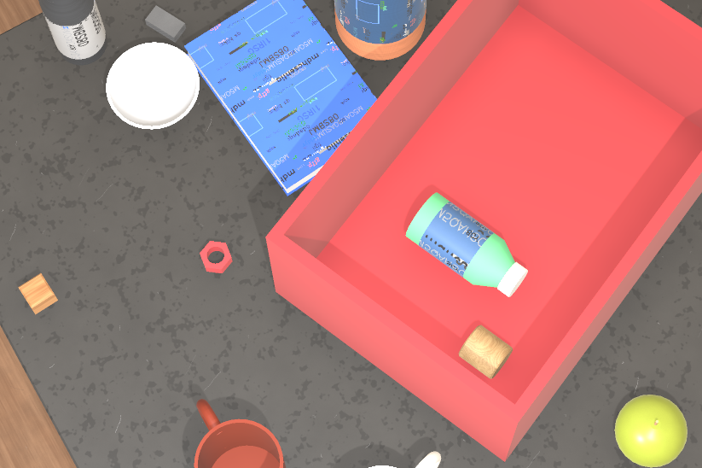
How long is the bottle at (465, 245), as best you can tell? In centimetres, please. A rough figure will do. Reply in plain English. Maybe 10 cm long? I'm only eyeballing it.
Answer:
The true length of the bottle at (465, 245), not its pixel size, is 11 cm.
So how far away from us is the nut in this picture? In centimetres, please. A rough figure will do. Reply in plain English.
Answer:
The depth of the nut is 175 cm.
